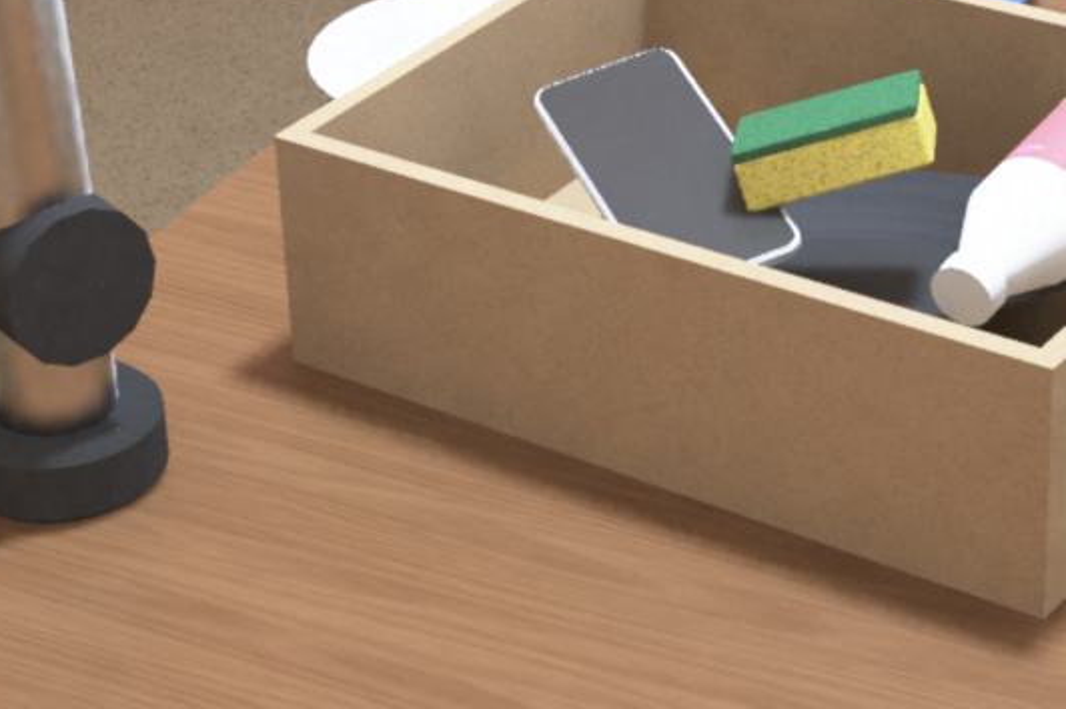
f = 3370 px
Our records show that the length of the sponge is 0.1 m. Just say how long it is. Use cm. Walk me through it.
True size = 10.0 cm, as given
No estimate is needed, so the answer is 10.0 cm.
